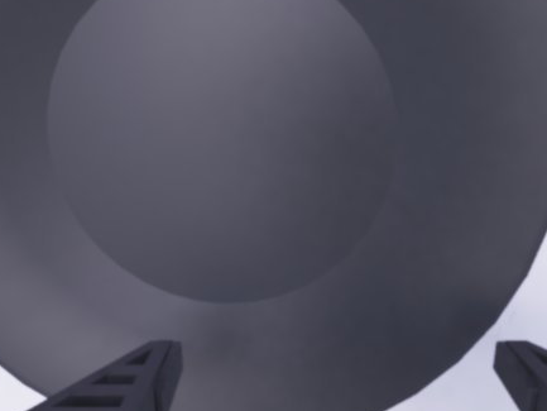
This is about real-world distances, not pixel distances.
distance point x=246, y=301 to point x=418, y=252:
5.9 cm
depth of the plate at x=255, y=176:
16.1 cm
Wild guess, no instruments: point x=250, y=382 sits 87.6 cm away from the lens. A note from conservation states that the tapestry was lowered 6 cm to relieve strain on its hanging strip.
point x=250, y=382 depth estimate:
16.9 cm
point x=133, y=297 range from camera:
17.3 cm
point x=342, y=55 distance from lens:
15 cm
